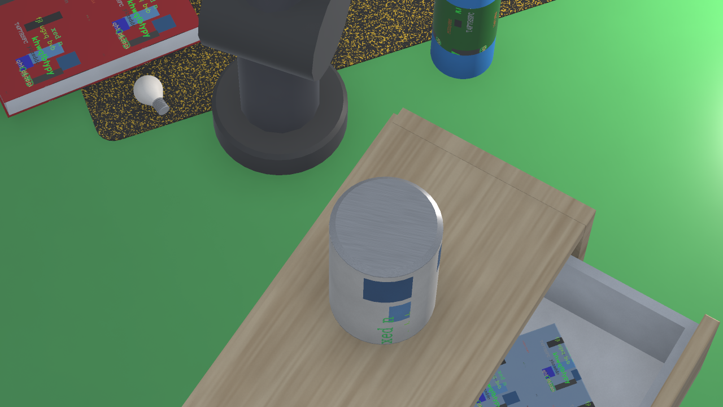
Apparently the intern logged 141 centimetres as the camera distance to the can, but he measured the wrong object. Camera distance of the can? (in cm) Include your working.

Actual span ≈ 7.2 cm
Edges: (329, 260), (439, 260)
Apparent span = 439 - 329 = 110 px
Focal length ≈ 1900 px
Depth = focal length × actual span / apparent span = 1900 × 7.2 / 110 = 124.4 cm
